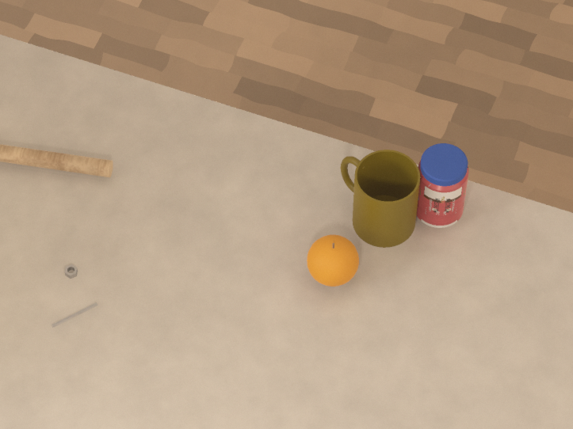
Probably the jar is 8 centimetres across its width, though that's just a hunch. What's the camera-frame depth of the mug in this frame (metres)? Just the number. 2.49
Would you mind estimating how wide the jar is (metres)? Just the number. 0.06
